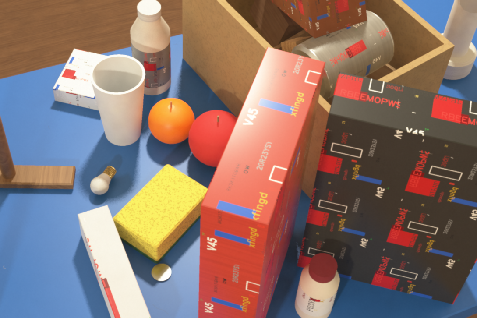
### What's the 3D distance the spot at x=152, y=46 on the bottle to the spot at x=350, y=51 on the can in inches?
10.6 inches.

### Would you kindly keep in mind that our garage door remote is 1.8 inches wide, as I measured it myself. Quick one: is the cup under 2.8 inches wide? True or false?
True.

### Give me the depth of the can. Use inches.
38.1 inches.

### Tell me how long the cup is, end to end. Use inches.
4.8 inches.

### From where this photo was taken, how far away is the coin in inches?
38.1 inches.

